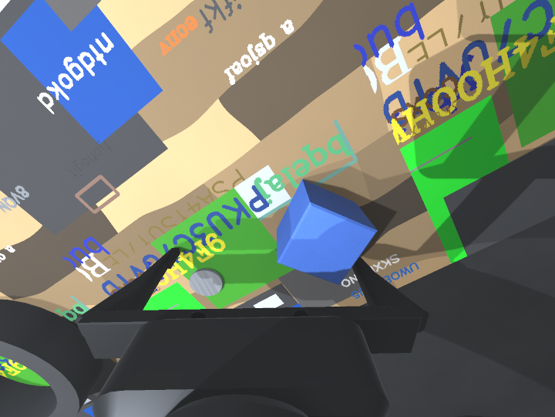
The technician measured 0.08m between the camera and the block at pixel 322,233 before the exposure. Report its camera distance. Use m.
0.08
